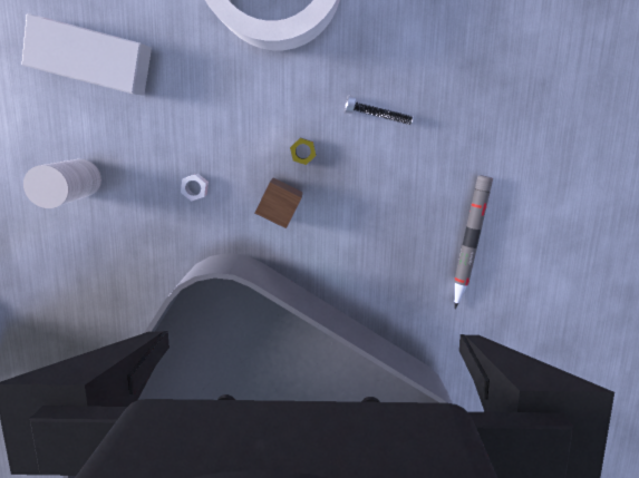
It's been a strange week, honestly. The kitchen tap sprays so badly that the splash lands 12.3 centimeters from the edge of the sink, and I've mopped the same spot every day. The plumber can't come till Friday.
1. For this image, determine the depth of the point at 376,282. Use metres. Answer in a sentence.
Its depth is about 0.412 m.
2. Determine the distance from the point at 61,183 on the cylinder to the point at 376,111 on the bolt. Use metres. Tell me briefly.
Estimated: 0.239 m.
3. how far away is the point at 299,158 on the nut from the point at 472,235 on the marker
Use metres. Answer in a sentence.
It comes to 0.159 m.
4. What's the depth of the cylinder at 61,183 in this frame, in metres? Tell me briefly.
Estimated at 0.336 m.
